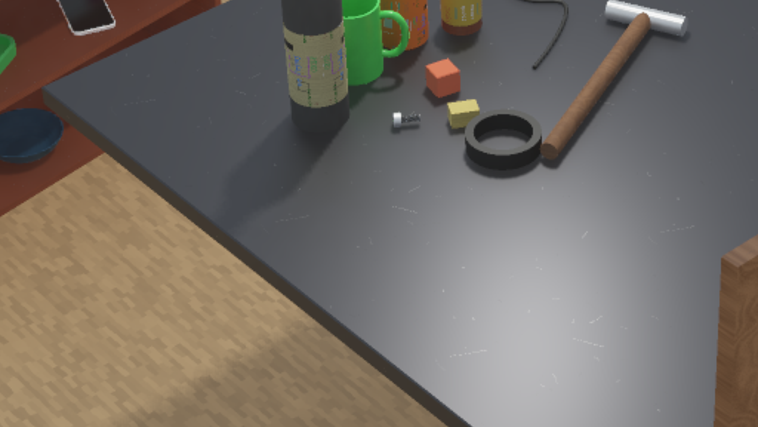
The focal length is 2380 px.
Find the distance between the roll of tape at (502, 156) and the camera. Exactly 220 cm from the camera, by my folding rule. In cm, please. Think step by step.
Distance ≈ 220.0 cm (as stated)
There's nothing to calculate: the depth is 220.0 cm.
